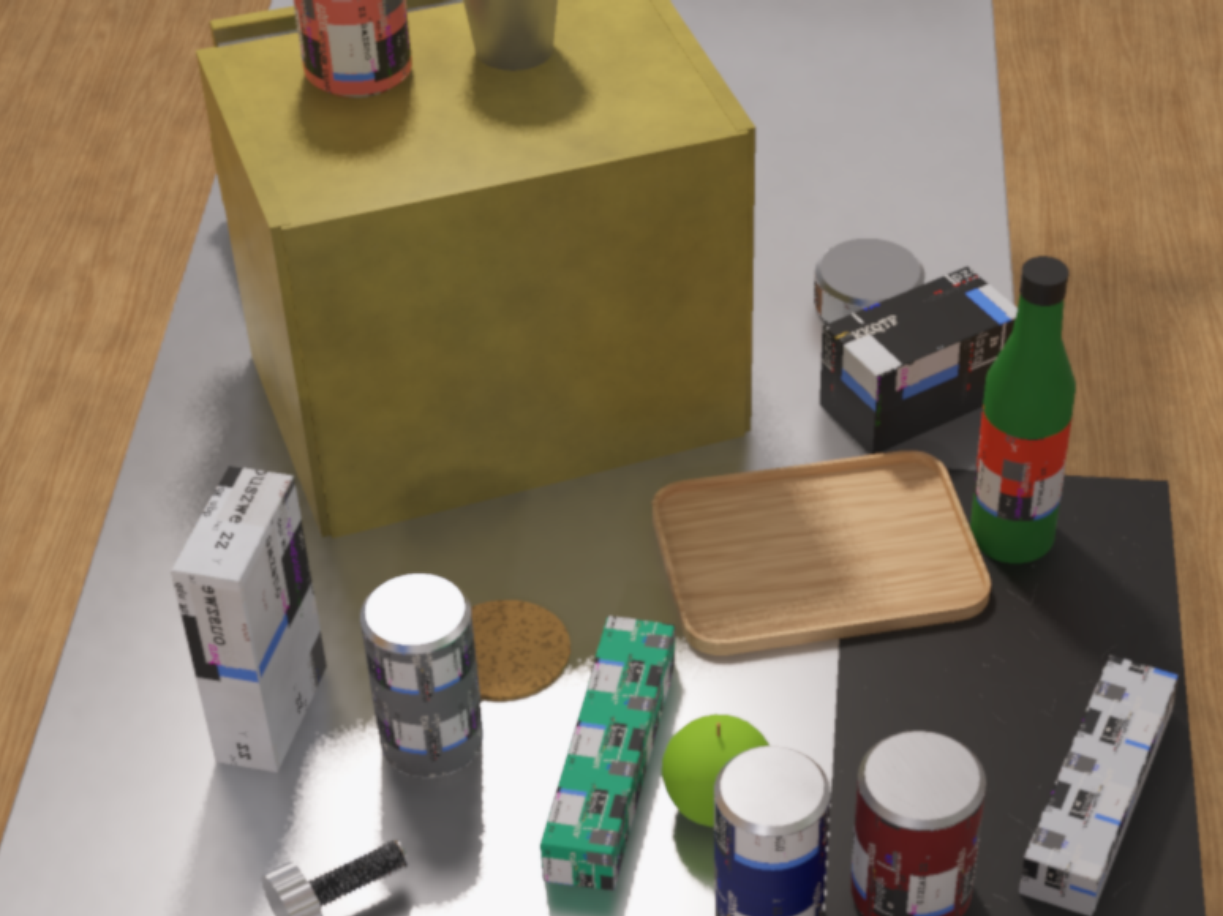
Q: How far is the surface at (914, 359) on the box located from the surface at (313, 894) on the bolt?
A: approx 1.9 ft
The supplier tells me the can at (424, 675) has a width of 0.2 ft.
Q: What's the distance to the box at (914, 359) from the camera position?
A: 5.3 ft.
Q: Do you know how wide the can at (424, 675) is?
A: 0.2 ft
